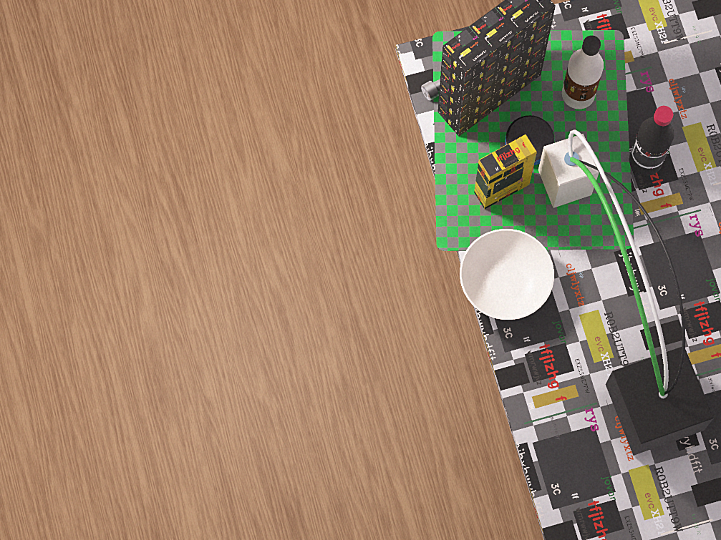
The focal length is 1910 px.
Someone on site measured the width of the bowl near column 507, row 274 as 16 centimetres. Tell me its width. The stated value is 16 centimetres.
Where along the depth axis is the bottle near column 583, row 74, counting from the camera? 325 centimetres.
